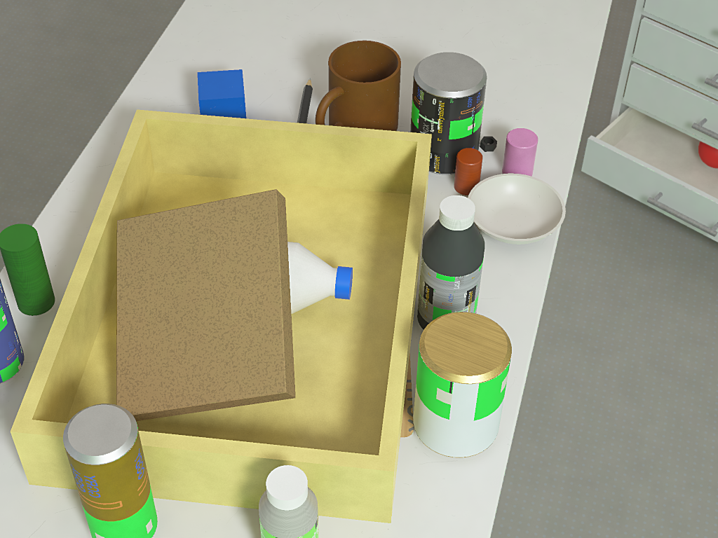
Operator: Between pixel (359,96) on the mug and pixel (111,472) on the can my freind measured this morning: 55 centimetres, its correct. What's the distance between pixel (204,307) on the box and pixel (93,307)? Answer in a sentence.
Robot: I get 13 centimetres.
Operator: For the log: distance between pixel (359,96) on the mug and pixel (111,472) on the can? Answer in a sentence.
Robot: It comes to 55 centimetres.
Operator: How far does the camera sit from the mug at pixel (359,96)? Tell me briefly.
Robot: 124.7 centimetres.
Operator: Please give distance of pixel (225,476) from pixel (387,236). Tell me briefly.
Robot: 35.3 centimetres
